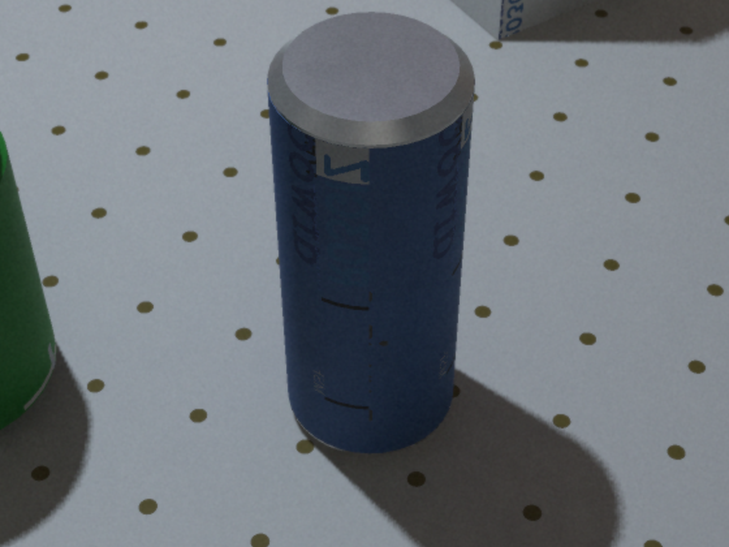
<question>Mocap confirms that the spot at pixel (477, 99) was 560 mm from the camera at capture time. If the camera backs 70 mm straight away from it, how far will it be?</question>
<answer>That comes to 630 mm.</answer>
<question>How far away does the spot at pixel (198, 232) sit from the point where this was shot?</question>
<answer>506 mm.</answer>
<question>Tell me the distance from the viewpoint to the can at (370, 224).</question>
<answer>That's 357 mm.</answer>
